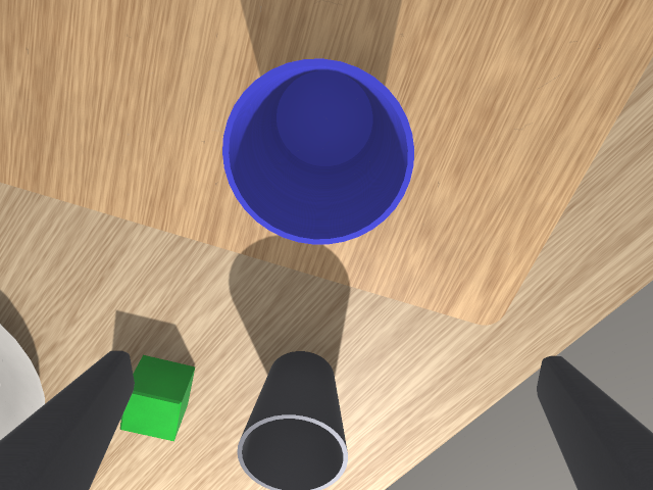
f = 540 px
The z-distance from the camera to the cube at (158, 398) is 375 mm.
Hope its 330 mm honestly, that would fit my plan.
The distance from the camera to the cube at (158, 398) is 375 mm.
